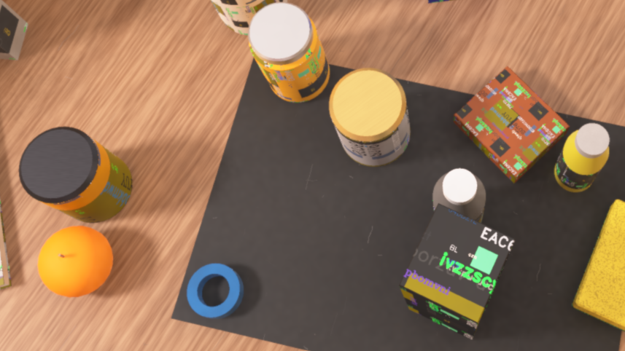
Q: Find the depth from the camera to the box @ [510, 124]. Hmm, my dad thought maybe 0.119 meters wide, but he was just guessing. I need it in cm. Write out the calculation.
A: Actual span ≈ 9.3 cm
Edges: (479, 91), (542, 155)
Span in pixels = √((542 - 479)² + (155 - 91)²) = 90 px
Focal length ≈ 930 px
Distance from the camera = focal length · actual span / span in pixels = 930 · 9.3 / 90 = 96.1 cm
